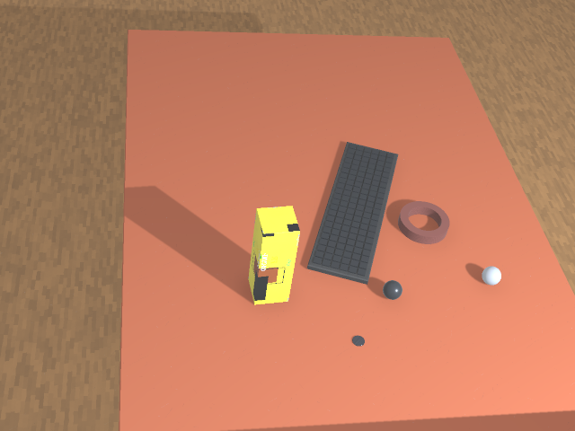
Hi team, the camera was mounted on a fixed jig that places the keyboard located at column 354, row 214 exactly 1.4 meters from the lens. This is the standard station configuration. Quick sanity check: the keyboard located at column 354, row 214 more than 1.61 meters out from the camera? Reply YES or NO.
NO
